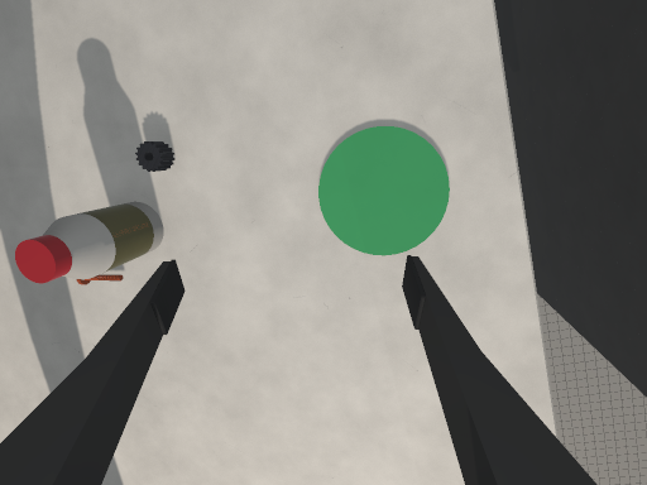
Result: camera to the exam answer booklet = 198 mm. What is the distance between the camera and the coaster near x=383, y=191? 288 mm
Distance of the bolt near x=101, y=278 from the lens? 345 mm
